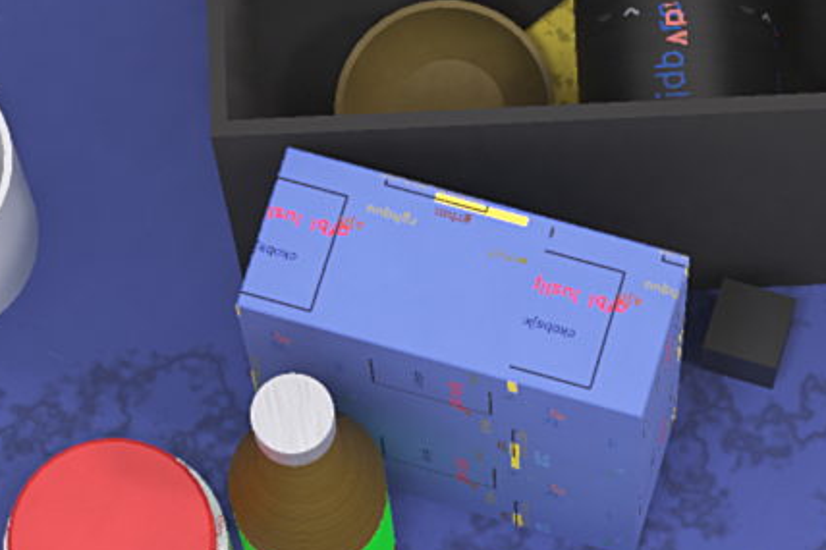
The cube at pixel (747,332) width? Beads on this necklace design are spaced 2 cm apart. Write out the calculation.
Distance from the camera: about 183.6 cm
Edge pixels: (711, 323), (783, 344)
Size in the image = sqrt((783 - 711)^2 + (344 - 323)^2) = 75 px
Focal length: about 4460 px
Physical size = distance from the camera * size in the image / focal length = 183.6 * 75 / 4460 = 3.1 cm
